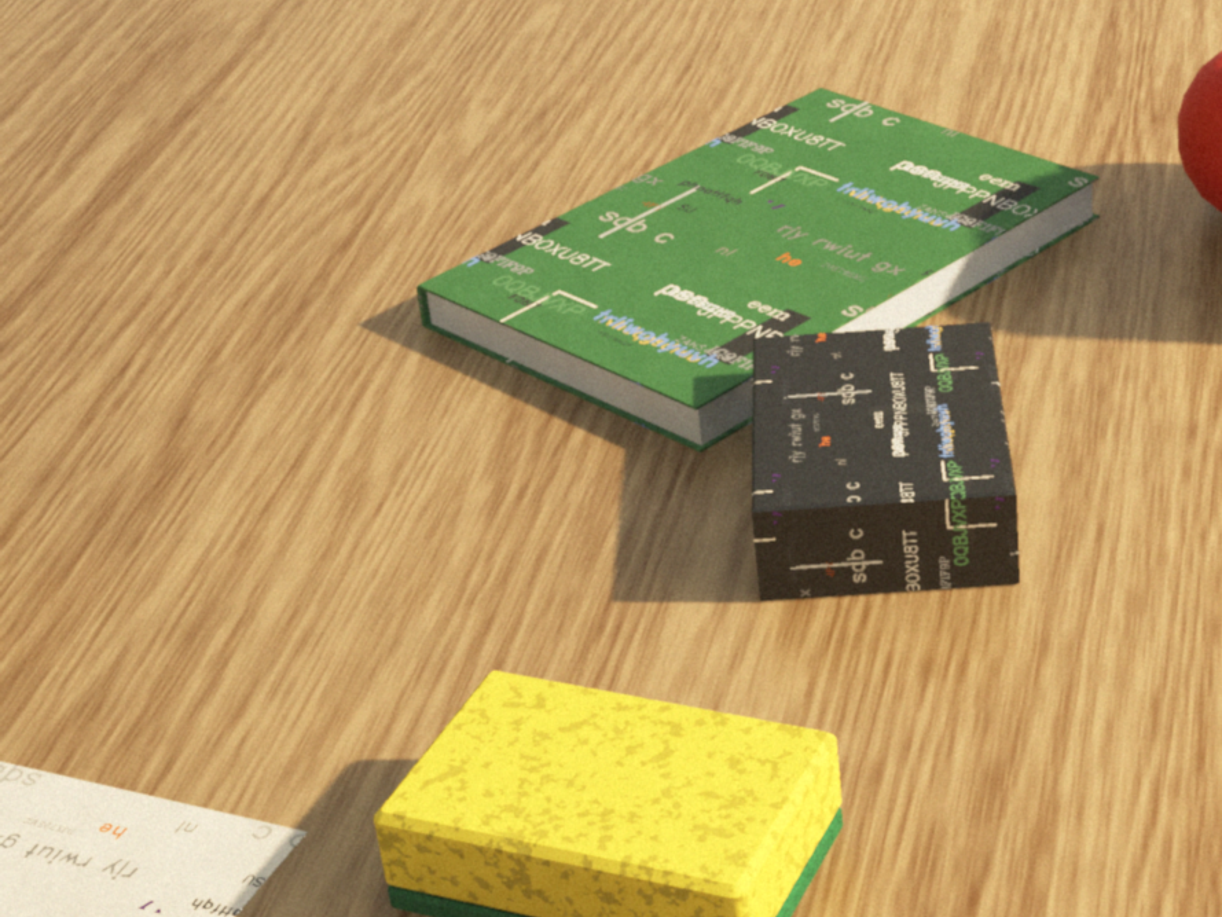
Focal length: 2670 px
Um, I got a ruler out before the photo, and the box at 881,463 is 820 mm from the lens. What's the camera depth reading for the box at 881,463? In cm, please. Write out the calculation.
Depth ≈ 82.0 cm (from the question)
No estimate is needed, so the answer is 82.0 cm.
